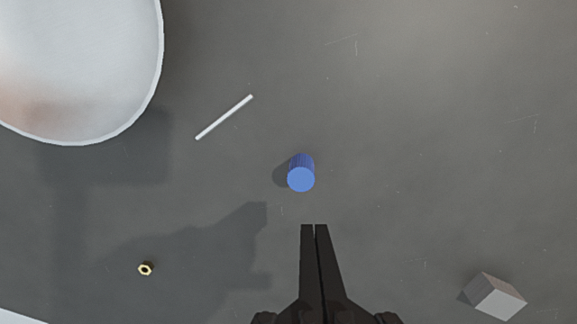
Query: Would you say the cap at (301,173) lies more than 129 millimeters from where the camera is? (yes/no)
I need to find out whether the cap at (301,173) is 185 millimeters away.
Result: yes
